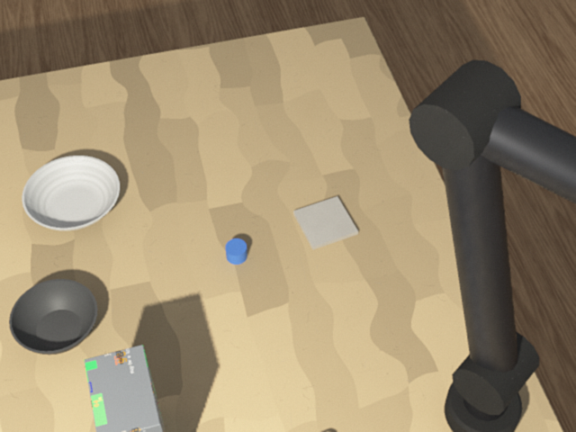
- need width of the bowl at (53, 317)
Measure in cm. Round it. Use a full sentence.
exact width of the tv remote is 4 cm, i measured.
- Edge to edge, the bowl at (53, 317) spans 11 cm.
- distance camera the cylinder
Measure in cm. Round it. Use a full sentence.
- The camera sees the cylinder at a depth of 124 cm.
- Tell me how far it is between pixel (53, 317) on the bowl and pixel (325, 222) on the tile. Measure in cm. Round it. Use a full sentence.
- Measured in 3D, the distance from pixel (53, 317) on the bowl to pixel (325, 222) on the tile is 40 cm.
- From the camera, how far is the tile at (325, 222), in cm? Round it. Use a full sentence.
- The tile at (325, 222) is at a depth of 129 cm.
